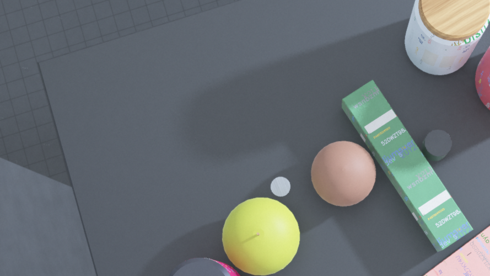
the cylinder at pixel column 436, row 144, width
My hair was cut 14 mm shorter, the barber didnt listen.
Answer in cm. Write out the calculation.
Depth ≈ 103.4 cm
Edges: (425, 156), (447, 133)
Apparent span = √((447 - 425)² + (156 - 133)²) = 32 px
Focal length ≈ 1000 px
Actual span = depth · apparent span / focal length = 103.4 · 32 / 1000 = 3.3 cm
